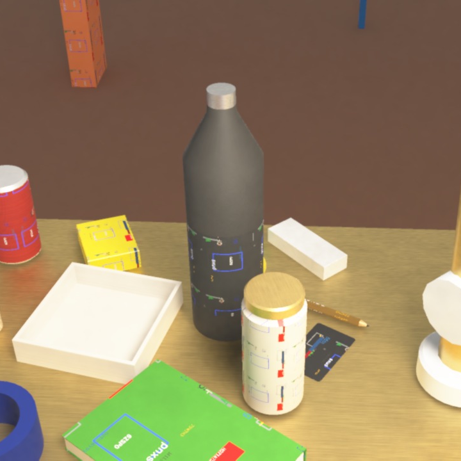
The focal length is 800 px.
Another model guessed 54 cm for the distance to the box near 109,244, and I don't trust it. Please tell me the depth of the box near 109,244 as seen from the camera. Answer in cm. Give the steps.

Real size ≈ 7.1 cm
Edges: (82, 251), (134, 240)
Apparent size = √((134 − 82)² + (251 − 240)²) = 53 px
Distance = focal length × real size / apparent size = 800 × 7.1 / 53 = 107.2 cm
